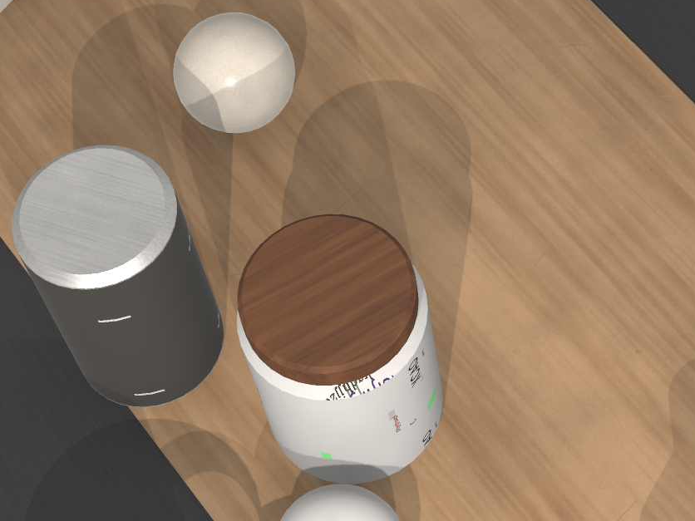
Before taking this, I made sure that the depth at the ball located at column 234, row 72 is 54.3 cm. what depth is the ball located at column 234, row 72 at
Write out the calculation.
Depth: about 54.3 cm, as given
No estimate is needed, so the answer is 54.3 cm.
